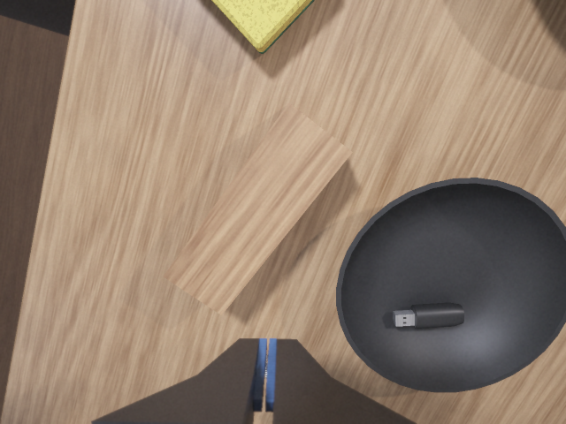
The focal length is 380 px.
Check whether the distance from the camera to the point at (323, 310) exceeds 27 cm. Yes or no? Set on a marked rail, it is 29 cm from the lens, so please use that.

yes

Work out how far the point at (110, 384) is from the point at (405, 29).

35 cm

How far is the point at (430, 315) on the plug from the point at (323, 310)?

8 cm

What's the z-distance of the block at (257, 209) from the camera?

22 cm

